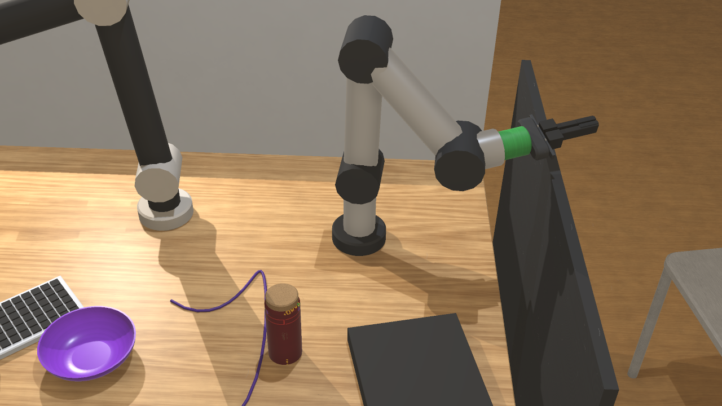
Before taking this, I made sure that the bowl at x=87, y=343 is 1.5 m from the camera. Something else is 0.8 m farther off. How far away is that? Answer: 2.3 m.
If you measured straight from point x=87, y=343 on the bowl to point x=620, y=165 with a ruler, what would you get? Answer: Around 2.36 m.
